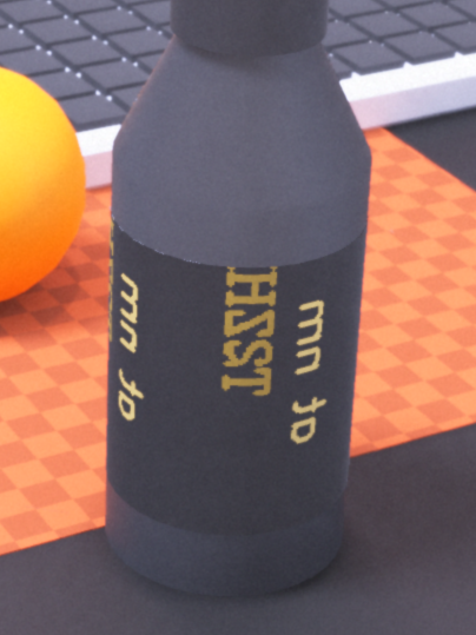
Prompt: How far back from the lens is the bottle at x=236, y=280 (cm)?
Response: Looks like 42 cm.

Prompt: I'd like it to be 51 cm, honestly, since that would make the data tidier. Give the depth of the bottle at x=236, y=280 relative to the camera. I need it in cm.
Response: Depth: 42 cm.

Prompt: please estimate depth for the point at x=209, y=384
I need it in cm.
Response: About 43 cm from the camera.

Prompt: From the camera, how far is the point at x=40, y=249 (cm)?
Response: I'd say 53 cm.

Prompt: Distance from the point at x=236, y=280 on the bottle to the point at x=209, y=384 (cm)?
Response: Close to 2 cm.

